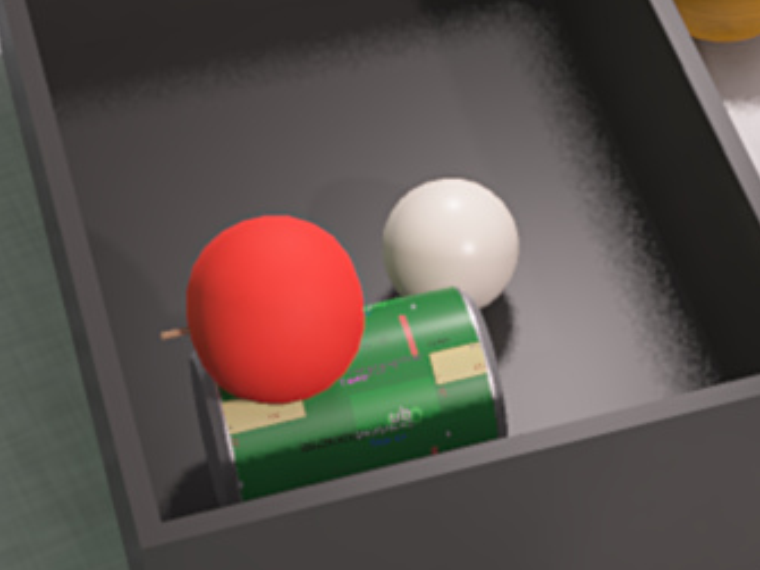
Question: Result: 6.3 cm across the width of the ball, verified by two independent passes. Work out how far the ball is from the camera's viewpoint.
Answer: 127.5 cm

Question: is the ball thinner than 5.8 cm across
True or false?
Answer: false

